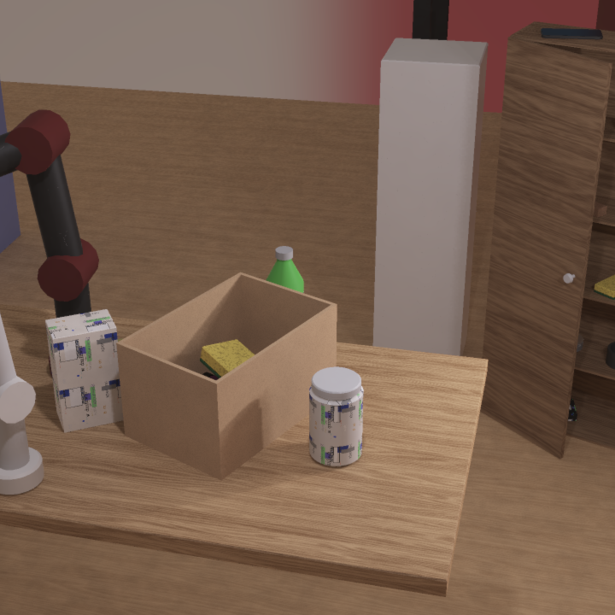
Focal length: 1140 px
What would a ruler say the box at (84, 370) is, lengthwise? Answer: 0.18 m.
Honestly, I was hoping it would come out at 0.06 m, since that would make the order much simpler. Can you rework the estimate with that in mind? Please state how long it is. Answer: 0.18 m.
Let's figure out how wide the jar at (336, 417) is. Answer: 0.08 m.
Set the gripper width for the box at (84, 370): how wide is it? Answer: 0.1 m.
